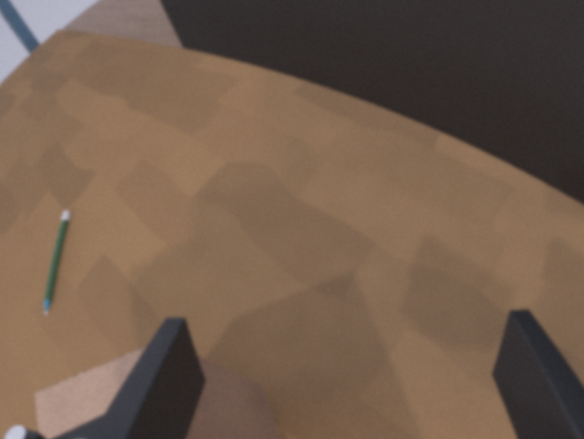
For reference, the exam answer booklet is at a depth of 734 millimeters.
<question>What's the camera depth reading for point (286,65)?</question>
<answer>759 millimeters</answer>
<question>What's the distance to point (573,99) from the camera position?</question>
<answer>371 millimeters</answer>
